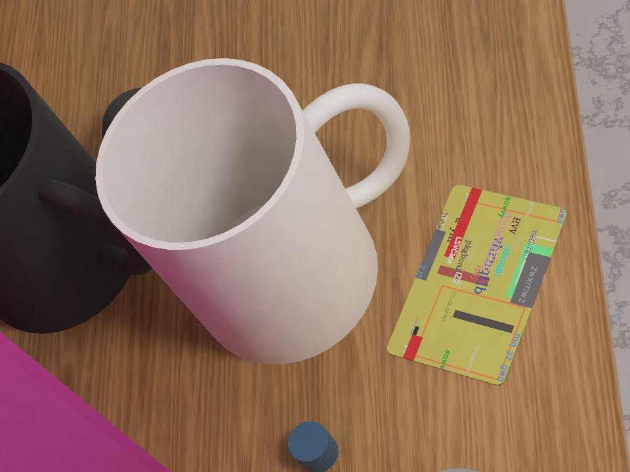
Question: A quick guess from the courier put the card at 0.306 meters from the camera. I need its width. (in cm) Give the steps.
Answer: Depth ≈ 57.7 cm
Endpoints: (422, 261), (534, 302)
Size in the image = √((534 − 422)² + (302 − 261)²) = 119 px
Focal length ≈ 1330 px
Physical size = depth × size in the image ÷ focal length = 57.7 × 119 ÷ 1330 = 5.2 cm
